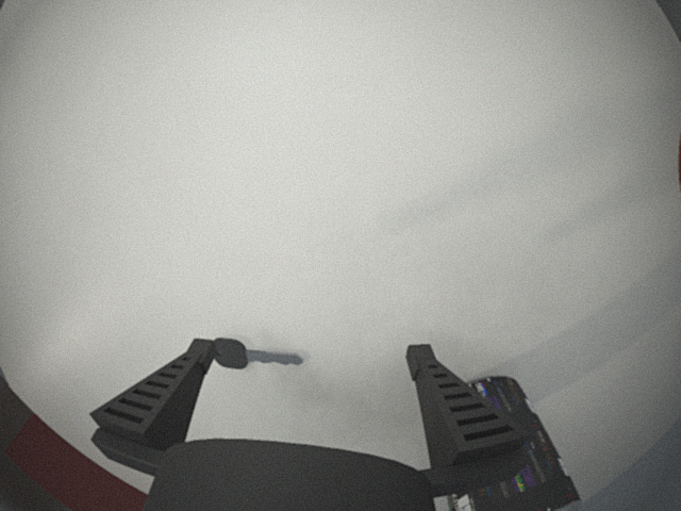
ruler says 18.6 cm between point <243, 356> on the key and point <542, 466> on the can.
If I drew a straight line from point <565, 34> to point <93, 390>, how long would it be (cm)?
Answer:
roughly 48.2 cm
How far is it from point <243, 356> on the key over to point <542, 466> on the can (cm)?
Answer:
18.6 cm
